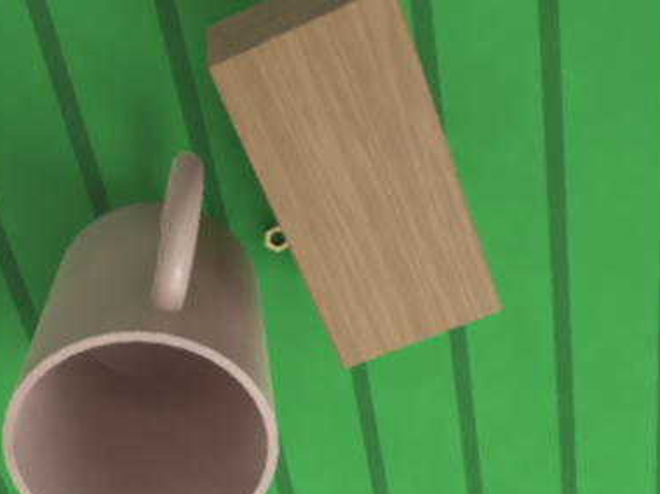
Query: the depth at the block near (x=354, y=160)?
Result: Relative to the camera, the block near (x=354, y=160) sits at a depth of 24.2cm.
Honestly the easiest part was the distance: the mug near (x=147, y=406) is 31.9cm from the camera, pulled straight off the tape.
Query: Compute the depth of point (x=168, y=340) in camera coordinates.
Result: The depth of point (x=168, y=340) is 22.1cm.
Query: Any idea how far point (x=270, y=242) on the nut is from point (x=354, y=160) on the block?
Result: In the real scene, point (x=270, y=242) on the nut and point (x=354, y=160) on the block are separated by 8.4cm, point to point.
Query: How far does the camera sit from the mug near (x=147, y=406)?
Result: The camera sees the mug near (x=147, y=406) at a depth of 31.9cm.
